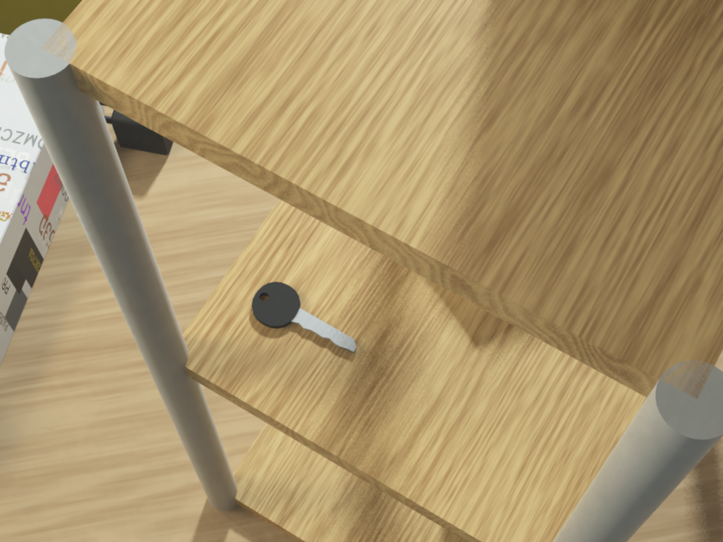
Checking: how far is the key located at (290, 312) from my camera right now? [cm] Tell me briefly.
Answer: It's about 49.9 cm away.
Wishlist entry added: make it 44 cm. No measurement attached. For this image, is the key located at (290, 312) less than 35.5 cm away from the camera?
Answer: no
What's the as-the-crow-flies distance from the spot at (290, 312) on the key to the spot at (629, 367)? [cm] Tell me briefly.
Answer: Roughly 25 cm in a straight line.
